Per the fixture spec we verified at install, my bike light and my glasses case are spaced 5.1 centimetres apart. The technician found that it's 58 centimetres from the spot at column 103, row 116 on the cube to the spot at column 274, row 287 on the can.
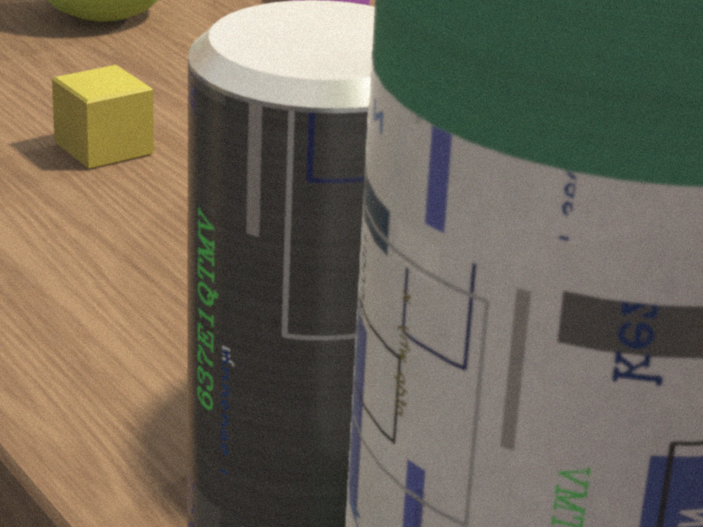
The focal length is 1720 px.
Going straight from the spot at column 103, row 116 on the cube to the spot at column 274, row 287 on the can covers 58 centimetres.
